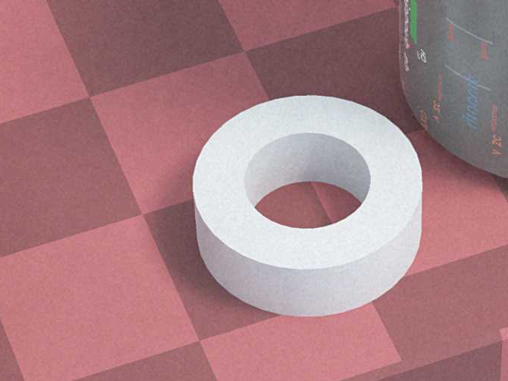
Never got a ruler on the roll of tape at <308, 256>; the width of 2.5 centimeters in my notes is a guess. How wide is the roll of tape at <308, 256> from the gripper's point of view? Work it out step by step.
Distance from the camera ~ 68.1 cm
Edges: (194, 205), (421, 205)
Size in pixels = 421 - 194 = 227 px
Focal length ~ 2730 px
Actual size = distance from the camera * size in pixels / focal length = 68.1 * 227 / 2730 = 5.7 cm
